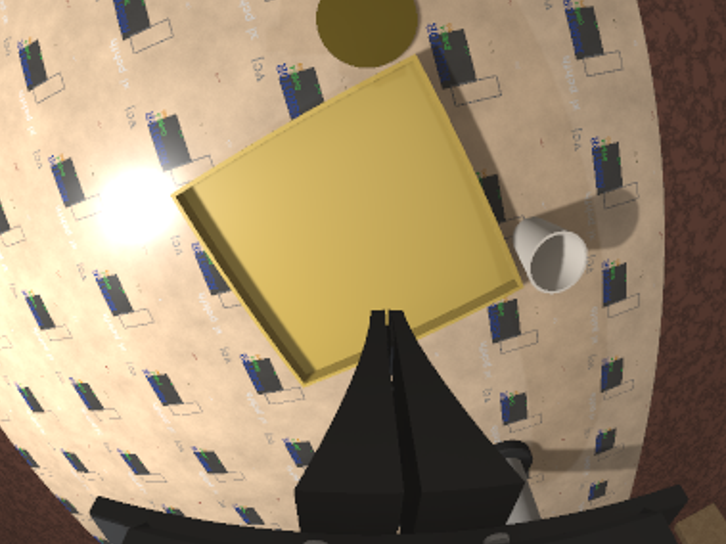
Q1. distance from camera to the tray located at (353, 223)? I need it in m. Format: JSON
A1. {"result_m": 0.461}

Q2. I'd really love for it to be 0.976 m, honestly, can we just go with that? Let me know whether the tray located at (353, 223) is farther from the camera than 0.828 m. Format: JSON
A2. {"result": false}

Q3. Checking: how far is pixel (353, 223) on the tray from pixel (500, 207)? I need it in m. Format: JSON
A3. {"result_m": 0.162}

